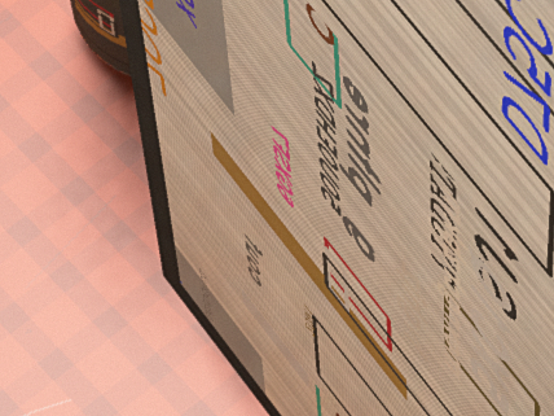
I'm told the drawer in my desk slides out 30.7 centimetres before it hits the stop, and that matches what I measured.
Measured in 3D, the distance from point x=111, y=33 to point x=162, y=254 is 12.2 centimetres.
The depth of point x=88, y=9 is 82.8 centimetres.
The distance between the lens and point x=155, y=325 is 81.4 centimetres.
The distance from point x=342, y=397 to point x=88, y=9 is 20.8 centimetres.
